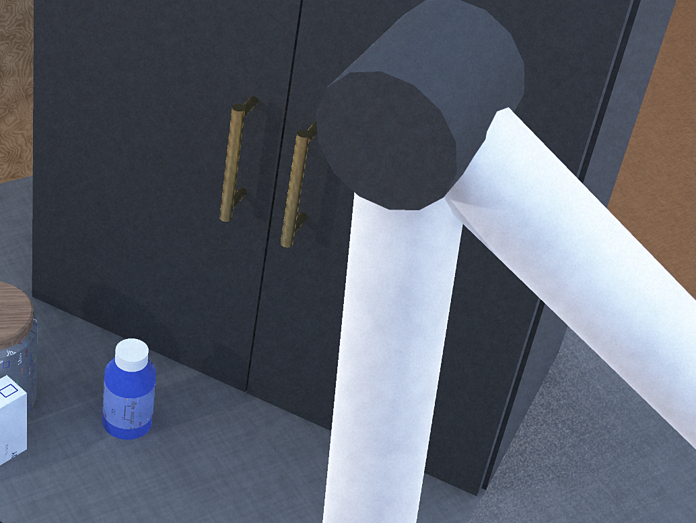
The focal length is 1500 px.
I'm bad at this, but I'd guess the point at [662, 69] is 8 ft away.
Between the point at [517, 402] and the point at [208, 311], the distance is 1 ft.
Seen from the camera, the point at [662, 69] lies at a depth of 11 ft.
